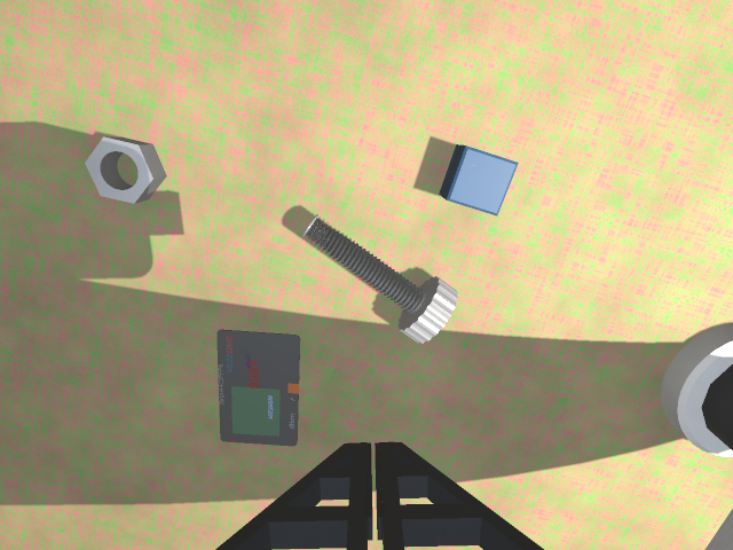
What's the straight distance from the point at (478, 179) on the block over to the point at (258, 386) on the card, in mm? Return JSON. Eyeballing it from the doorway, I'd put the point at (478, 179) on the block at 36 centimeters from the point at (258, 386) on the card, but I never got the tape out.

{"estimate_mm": 193}

